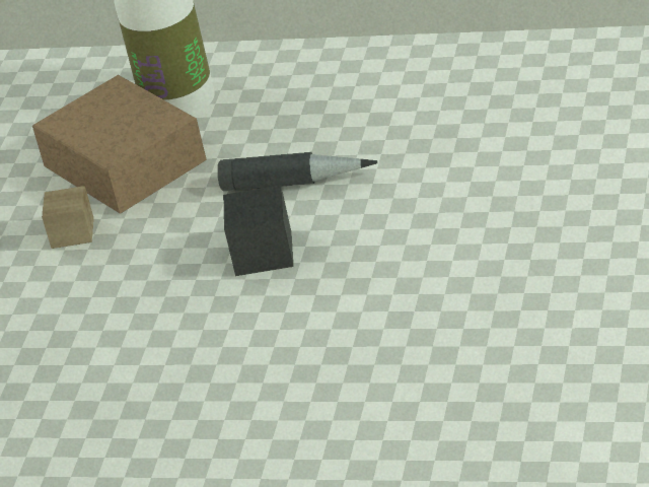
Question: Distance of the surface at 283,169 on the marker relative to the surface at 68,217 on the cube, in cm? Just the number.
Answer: 12.3

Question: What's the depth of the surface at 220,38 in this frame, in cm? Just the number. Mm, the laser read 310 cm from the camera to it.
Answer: 310

